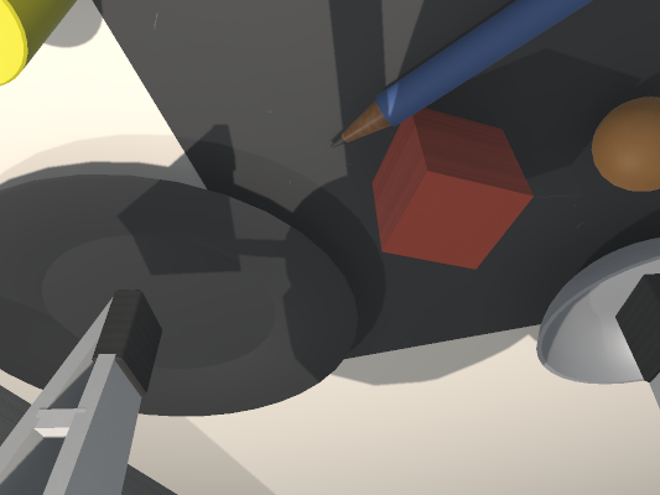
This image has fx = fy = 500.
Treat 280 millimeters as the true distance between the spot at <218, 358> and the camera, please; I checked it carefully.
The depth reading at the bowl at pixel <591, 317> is 263 millimeters.
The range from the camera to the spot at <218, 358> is 280 millimeters.
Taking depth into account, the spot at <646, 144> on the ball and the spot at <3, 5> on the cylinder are 170 millimeters apart.
